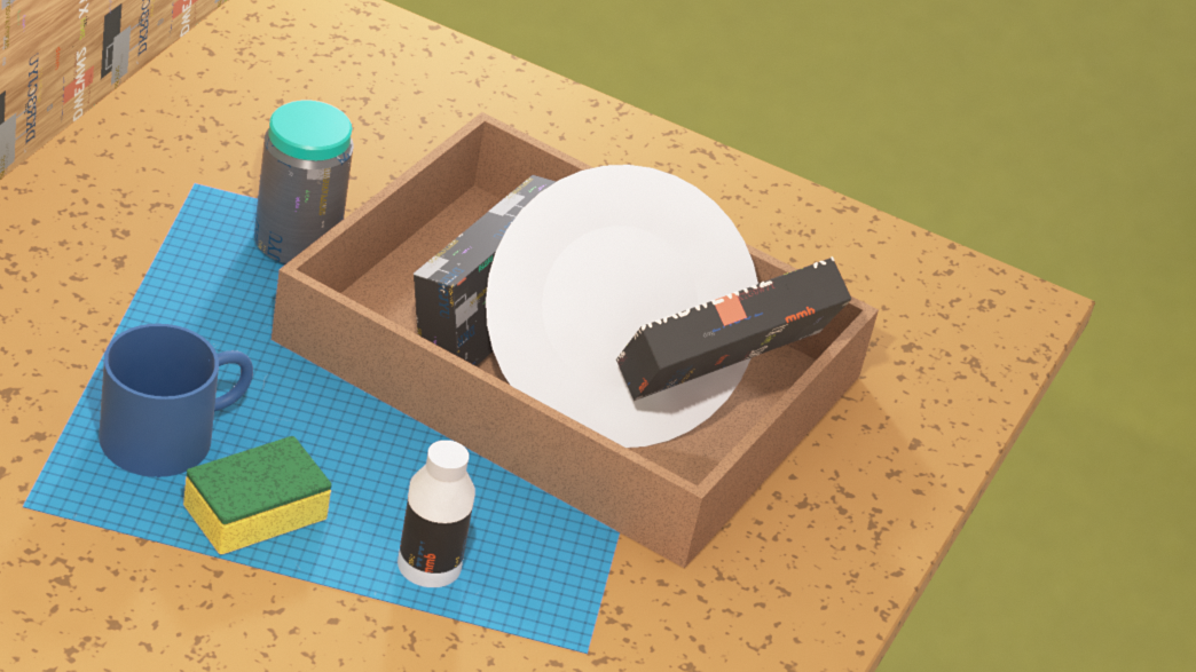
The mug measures 0.09 m across.
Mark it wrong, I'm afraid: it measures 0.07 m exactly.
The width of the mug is 0.07 m.
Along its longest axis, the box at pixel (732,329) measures 0.14 m.
